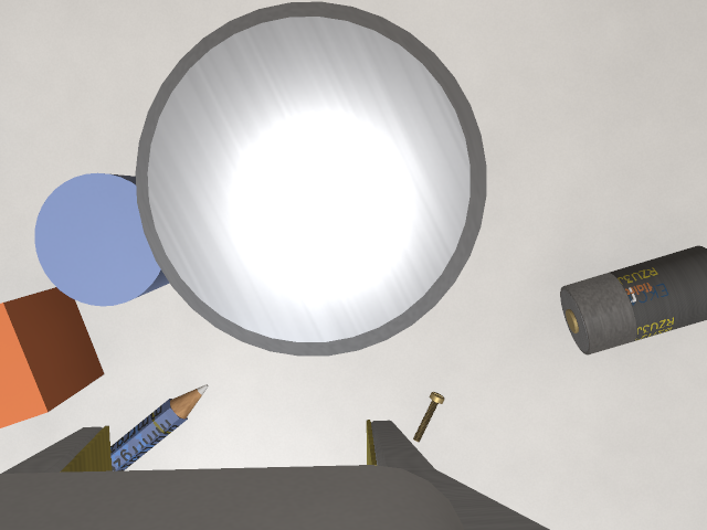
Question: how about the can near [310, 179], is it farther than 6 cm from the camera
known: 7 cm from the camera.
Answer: yes

